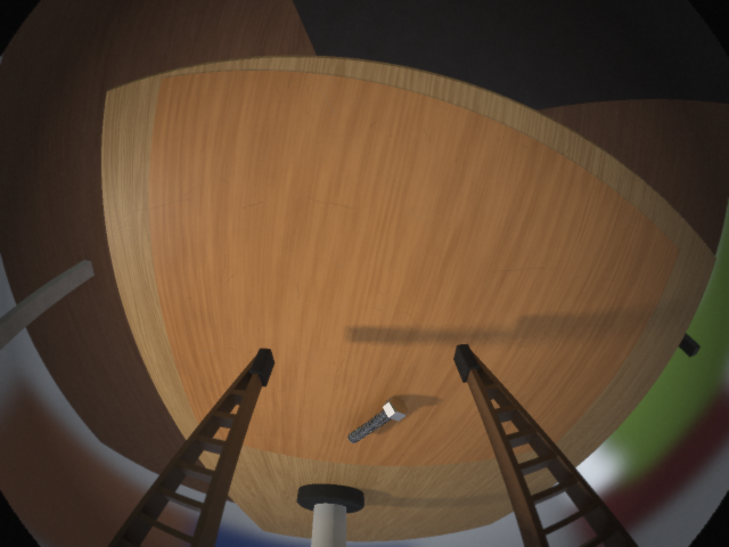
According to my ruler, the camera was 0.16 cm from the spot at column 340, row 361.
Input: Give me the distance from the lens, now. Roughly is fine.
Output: That 0.16 cm doesn't fit this picture. I'd estimate 0.16 m.
